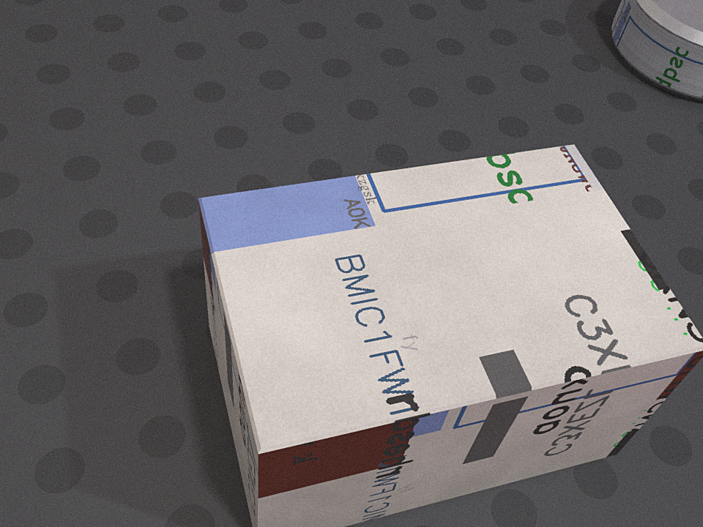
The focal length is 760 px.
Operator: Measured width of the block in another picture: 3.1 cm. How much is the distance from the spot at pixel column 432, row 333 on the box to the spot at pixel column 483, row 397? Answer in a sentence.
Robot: The spot at pixel column 432, row 333 on the box and the spot at pixel column 483, row 397 are 2.1 cm apart.
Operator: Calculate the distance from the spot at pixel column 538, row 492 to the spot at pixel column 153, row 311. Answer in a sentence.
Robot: The 3D distance between the spot at pixel column 538, row 492 and the spot at pixel column 153, row 311 comes to 14.3 cm.
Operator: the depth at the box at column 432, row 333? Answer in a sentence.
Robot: Measured from the camera, the box at column 432, row 333 is 19.2 cm away.
